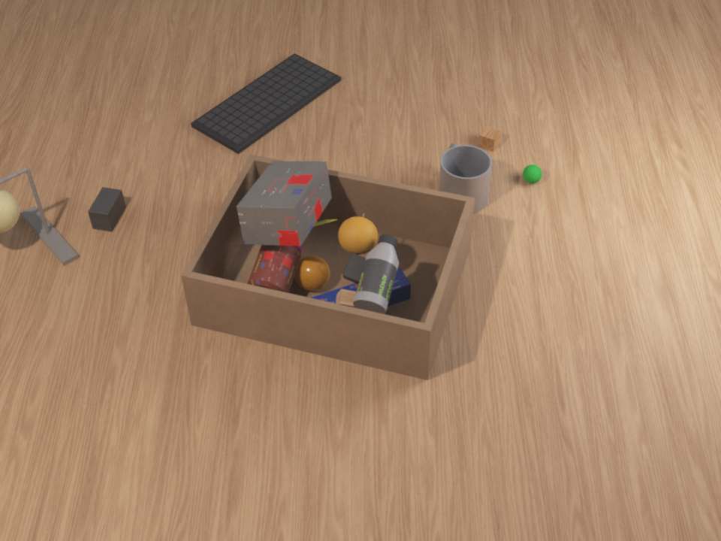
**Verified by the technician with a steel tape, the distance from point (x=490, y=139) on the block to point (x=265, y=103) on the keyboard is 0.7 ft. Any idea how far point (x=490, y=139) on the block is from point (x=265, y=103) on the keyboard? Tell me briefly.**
Straight line: 0.7 ft.

